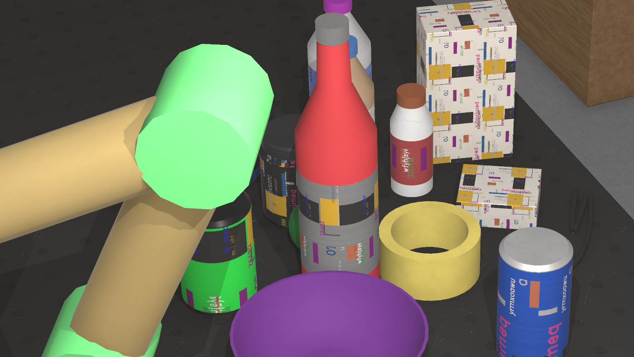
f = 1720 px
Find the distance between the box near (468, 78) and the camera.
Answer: About 181.1 centimetres.
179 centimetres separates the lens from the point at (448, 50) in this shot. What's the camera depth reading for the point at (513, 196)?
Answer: 176 centimetres from the camera.
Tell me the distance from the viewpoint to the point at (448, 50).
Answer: 179 centimetres.
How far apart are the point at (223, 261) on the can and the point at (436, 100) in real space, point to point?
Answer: It comes to 33.3 centimetres.
